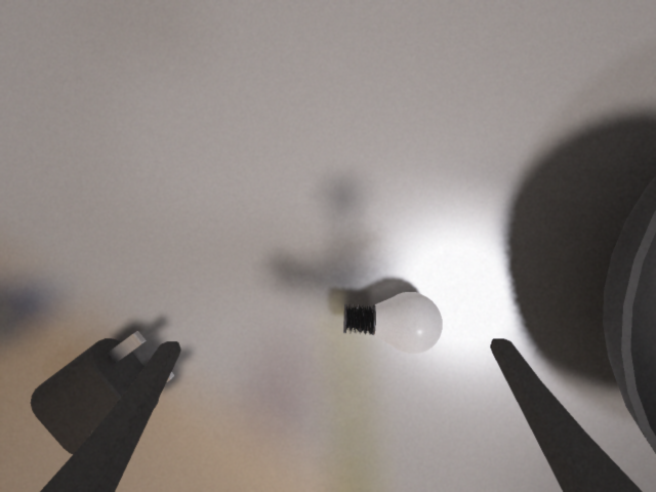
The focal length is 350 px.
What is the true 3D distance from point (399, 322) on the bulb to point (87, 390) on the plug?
about 14 cm

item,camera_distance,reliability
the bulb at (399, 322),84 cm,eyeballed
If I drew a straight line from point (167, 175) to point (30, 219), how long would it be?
about 7 cm

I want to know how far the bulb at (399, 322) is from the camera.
about 15 cm

